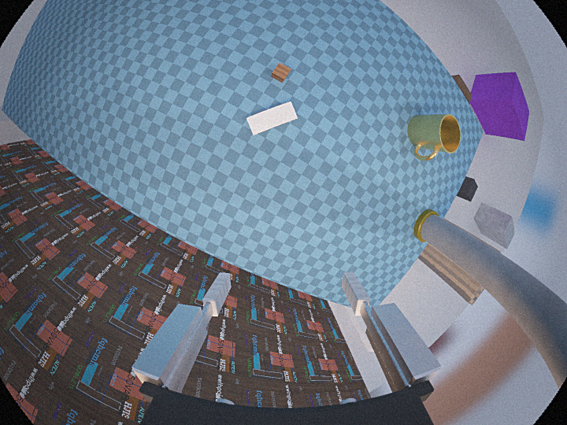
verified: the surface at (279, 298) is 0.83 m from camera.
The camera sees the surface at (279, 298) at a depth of 0.83 m.
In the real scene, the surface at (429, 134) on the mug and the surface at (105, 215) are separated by 1.105 m, point to point.
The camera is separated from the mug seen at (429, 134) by 0.398 m.
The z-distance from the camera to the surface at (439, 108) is 0.464 m.
